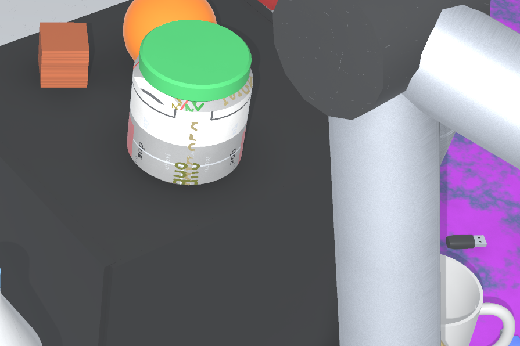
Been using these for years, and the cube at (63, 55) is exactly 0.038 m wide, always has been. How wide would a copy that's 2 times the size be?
It works out to 0.076 m.
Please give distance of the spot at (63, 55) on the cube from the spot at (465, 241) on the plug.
0.479 m
